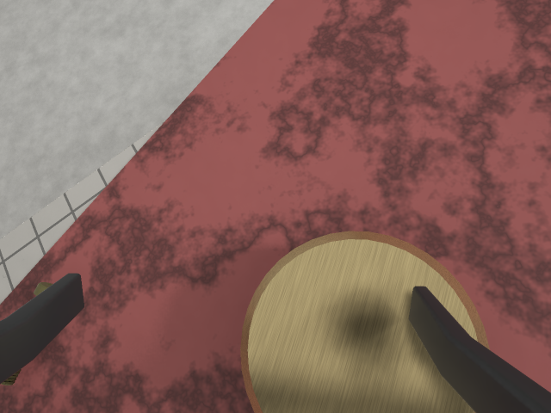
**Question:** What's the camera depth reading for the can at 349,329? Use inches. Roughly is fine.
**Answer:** approximately 5 inches

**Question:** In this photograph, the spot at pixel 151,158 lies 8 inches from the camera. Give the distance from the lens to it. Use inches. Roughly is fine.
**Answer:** 8 inches

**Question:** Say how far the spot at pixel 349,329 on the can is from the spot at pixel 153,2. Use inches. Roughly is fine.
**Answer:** approximately 56 inches

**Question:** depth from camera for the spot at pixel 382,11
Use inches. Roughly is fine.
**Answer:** approximately 8 inches

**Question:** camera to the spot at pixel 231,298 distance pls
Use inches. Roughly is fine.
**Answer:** approximately 7 inches

